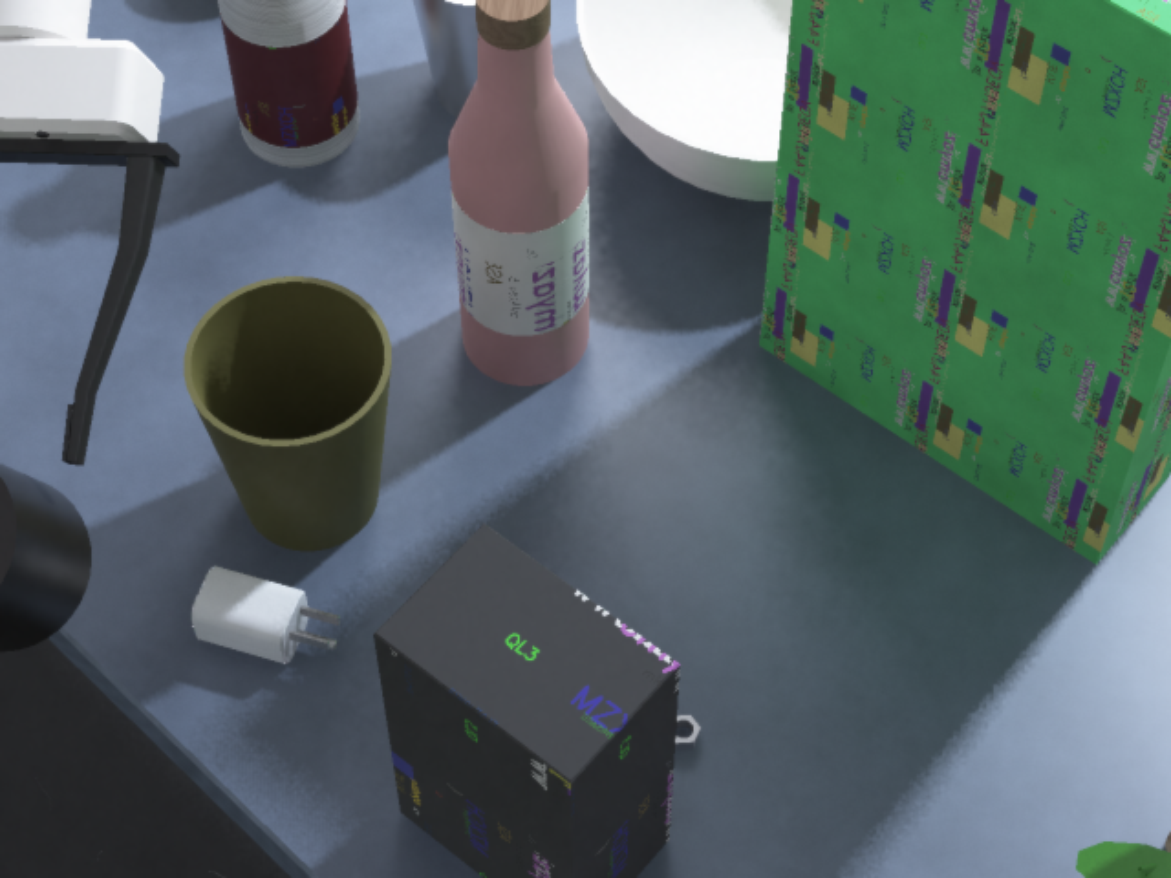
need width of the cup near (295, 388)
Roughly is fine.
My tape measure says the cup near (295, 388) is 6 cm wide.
6 cm
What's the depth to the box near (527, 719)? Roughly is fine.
The camera is 67 cm from the box near (527, 719).
